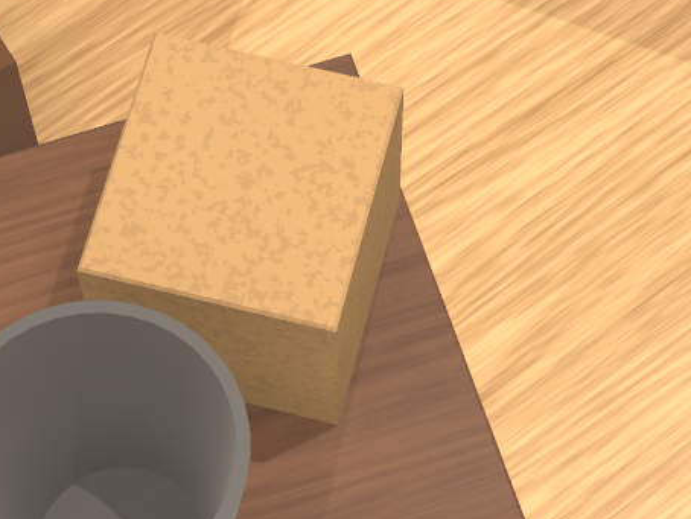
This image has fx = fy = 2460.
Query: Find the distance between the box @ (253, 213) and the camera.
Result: About 22.3 inches.
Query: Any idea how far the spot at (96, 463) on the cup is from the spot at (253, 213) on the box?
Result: Approximately 3.1 inches.
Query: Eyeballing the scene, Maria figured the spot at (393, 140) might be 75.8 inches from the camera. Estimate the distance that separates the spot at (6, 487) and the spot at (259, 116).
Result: I get 4.1 inches.
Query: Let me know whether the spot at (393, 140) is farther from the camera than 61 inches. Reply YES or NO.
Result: NO.
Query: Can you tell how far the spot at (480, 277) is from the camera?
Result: Roughly 27.6 inches.
